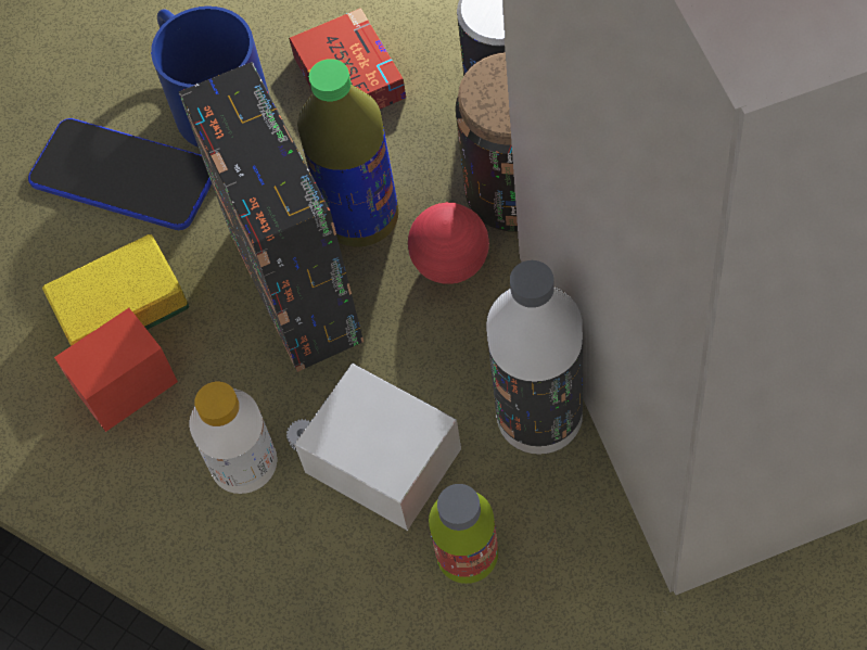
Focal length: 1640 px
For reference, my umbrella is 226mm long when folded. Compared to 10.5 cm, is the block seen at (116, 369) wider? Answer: nope
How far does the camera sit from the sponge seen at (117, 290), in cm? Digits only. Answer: 133
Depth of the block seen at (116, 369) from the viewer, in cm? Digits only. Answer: 126.4
